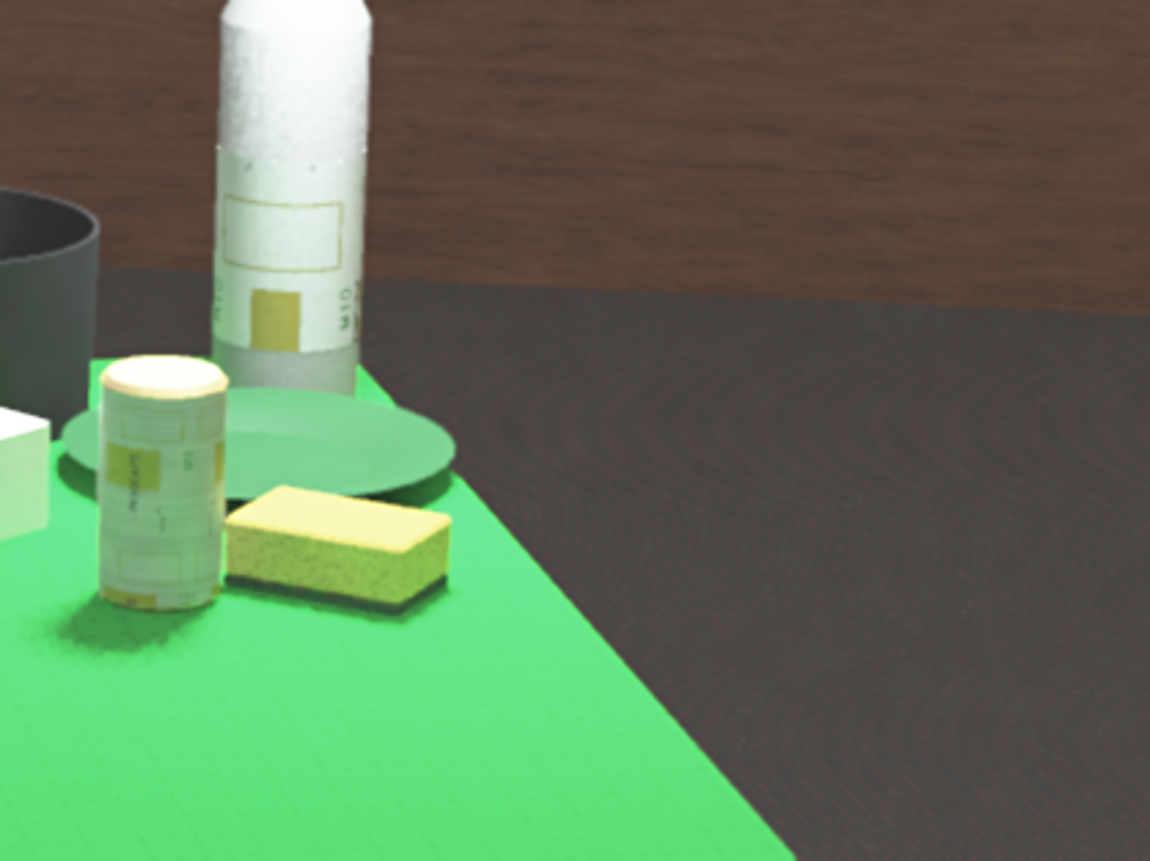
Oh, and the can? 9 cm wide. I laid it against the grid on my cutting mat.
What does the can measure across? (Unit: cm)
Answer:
9 cm.
